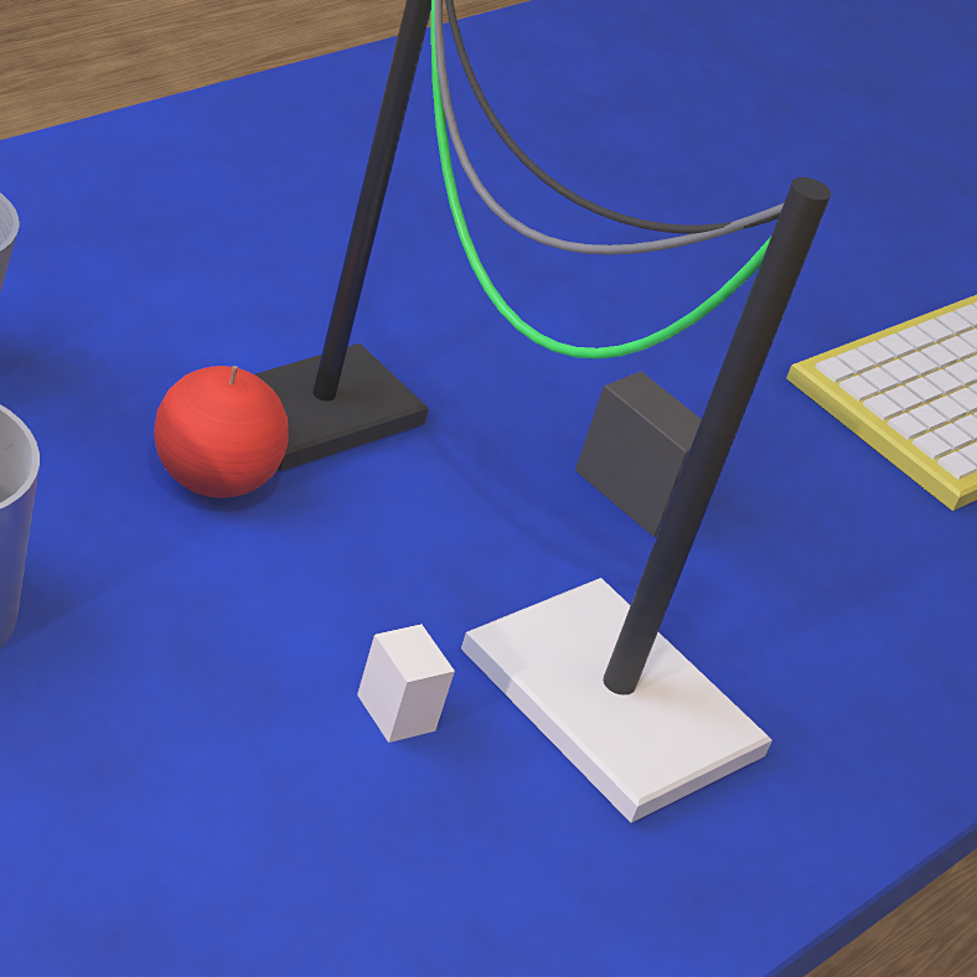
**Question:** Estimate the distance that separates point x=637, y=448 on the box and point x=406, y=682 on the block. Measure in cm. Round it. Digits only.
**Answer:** 23

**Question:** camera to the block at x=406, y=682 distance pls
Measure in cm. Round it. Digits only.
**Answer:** 99

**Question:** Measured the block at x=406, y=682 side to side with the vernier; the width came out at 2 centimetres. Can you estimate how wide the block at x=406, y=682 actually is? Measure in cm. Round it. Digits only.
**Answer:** 2

